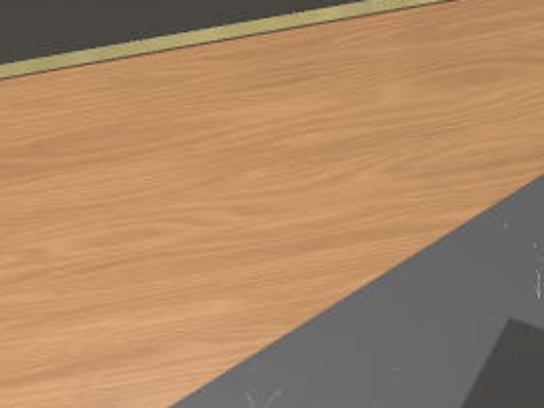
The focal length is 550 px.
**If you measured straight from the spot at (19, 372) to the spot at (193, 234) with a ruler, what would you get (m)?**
~0.128 m

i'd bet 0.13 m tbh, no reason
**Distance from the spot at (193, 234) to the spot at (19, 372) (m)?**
~0.128 m

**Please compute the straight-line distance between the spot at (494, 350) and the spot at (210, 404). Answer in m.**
~0.167 m

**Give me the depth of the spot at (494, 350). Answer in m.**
~0.299 m

